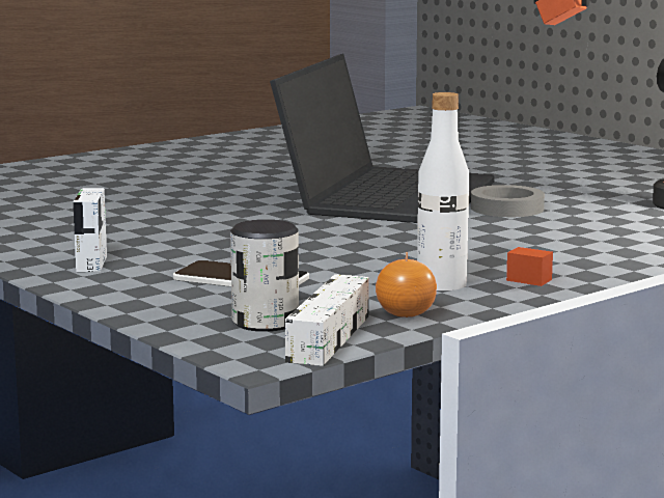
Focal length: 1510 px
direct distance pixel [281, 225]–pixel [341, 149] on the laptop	0.7 metres
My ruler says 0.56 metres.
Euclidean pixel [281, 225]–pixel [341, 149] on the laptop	0.56 metres
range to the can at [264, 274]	1.3 metres
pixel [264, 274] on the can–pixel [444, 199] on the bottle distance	0.21 metres
